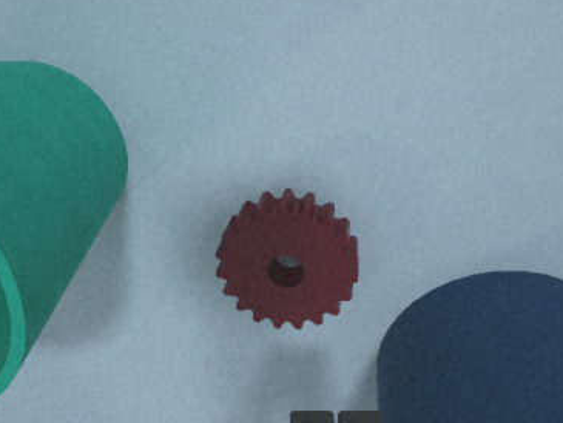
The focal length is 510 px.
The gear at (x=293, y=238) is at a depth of 16.2 cm.
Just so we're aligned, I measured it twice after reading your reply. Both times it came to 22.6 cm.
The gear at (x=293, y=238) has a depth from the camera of 22.6 cm.
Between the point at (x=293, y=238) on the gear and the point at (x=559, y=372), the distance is 11.6 cm.
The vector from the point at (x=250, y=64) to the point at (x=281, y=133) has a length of 3.1 cm.
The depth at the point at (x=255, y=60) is 21.6 cm.
